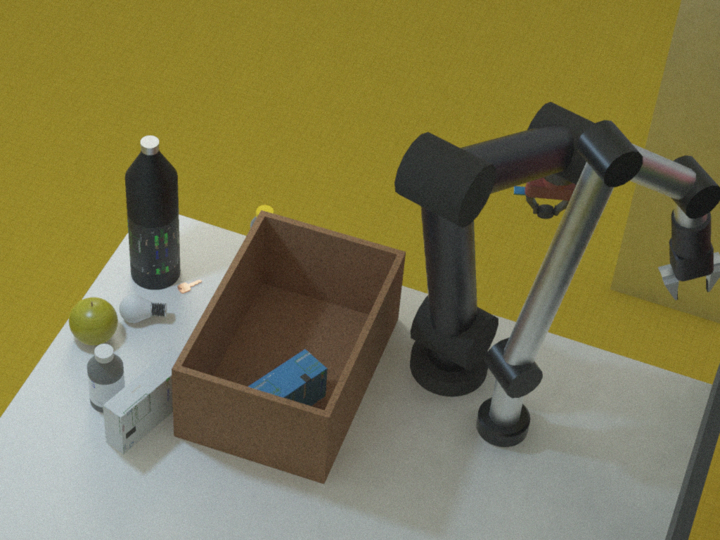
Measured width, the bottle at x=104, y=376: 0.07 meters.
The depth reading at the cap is 3.53 meters.
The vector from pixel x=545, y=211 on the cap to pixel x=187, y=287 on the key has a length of 0.79 meters.
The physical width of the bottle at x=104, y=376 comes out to 0.07 meters.
